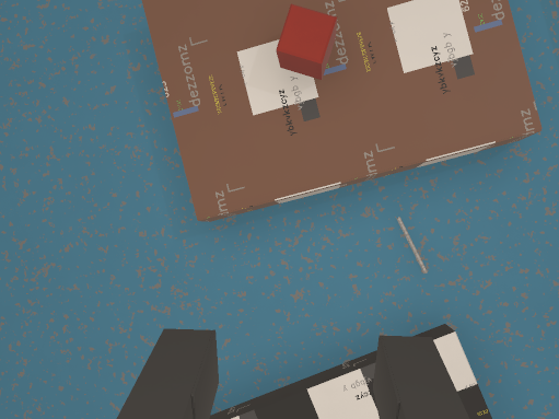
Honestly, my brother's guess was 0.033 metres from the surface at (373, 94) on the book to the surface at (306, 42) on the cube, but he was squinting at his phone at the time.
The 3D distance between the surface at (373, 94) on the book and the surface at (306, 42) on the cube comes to 0.06 metres.
